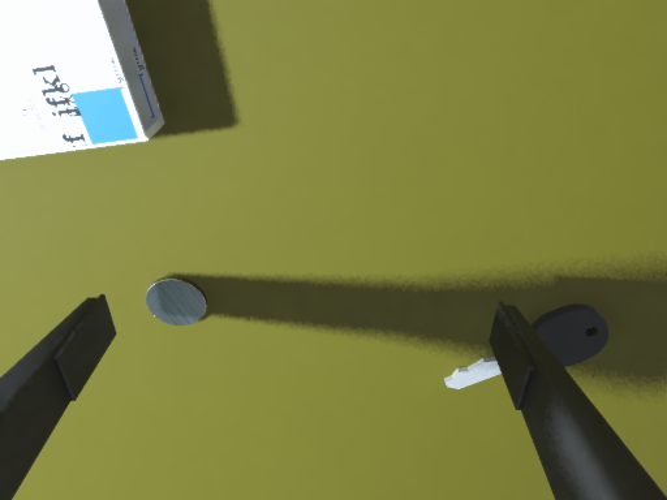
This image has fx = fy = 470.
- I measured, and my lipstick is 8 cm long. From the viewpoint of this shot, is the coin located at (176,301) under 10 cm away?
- Nope
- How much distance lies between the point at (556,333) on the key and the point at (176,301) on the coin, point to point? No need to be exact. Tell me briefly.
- ~12 cm
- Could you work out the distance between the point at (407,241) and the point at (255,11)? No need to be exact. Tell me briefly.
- Somewhere around 7 cm.
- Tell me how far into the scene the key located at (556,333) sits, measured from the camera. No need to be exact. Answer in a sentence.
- I'd say 15 cm.
